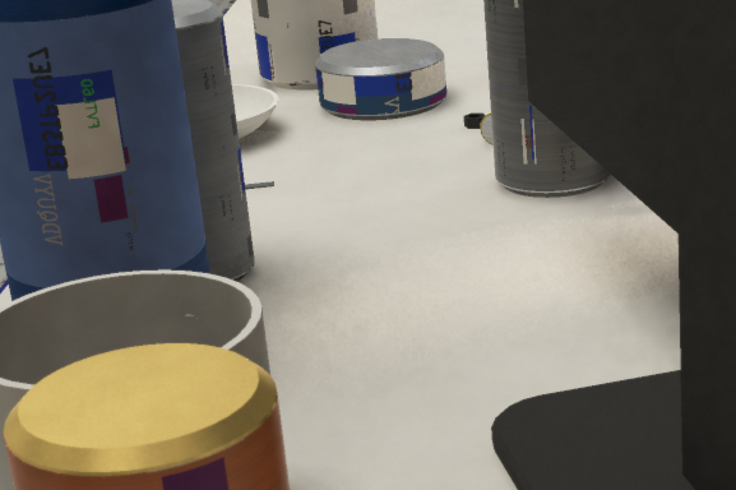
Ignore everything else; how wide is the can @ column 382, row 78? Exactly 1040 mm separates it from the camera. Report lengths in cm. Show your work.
Depth = 104.0 cm (given)
Edges: (316, 79), (445, 79)
Span in the image = 445 − 316 = 129 px
Focal length ≈ 1600 px
Physical span = depth × span in the image ÷ focal length = 104.0 × 129 ÷ 1600 = 8.4 cm
